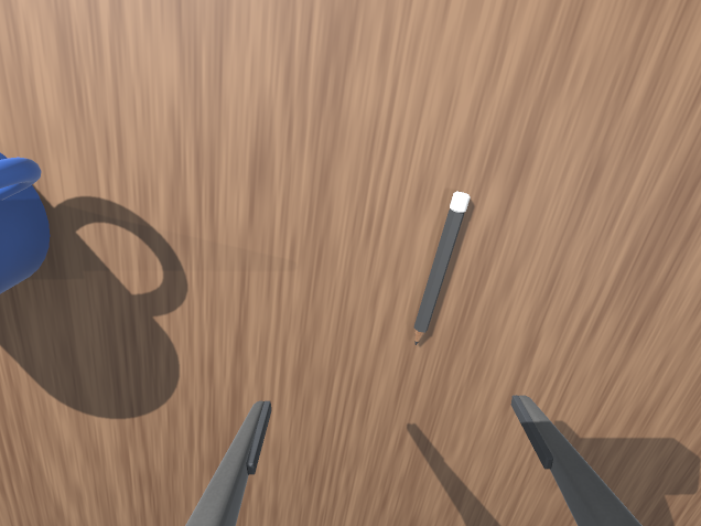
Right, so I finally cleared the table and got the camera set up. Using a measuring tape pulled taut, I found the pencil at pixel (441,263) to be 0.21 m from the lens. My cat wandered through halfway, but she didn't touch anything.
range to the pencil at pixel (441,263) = 0.21 m
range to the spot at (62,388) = 0.25 m
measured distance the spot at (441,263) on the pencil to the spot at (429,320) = 0.035 m
